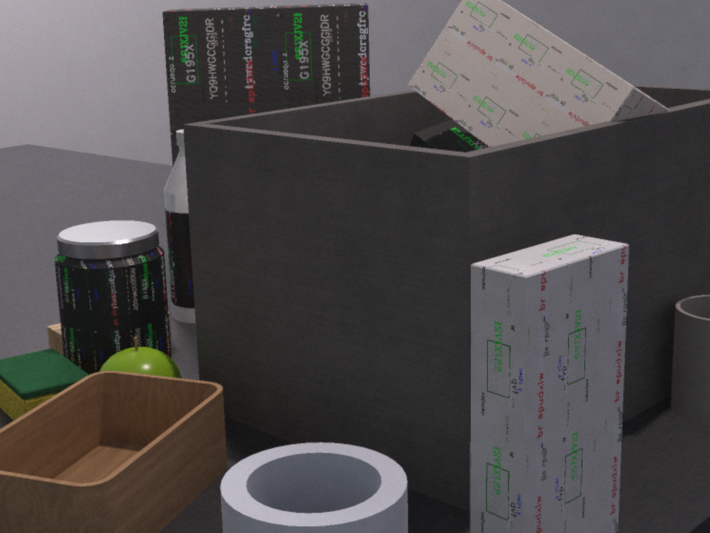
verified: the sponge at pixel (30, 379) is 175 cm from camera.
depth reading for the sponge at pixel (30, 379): 175 cm
